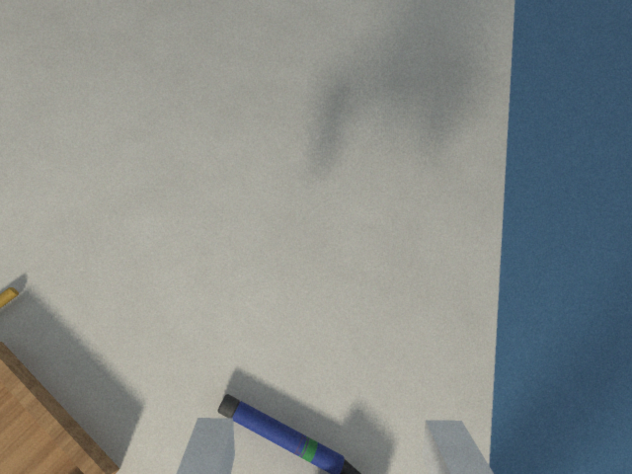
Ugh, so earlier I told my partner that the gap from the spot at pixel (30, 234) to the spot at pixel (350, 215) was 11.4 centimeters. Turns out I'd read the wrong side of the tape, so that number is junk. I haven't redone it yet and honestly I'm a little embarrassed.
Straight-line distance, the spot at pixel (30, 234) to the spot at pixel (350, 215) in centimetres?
Approximately 24.2 centimeters.
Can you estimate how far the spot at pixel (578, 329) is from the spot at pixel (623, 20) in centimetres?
Roughly 190.9 centimeters in a straight line.
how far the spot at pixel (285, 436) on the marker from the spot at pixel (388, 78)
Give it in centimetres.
About 34.4 centimeters.
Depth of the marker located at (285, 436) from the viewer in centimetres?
Roughly 21.2 centimeters from the viewpoint.
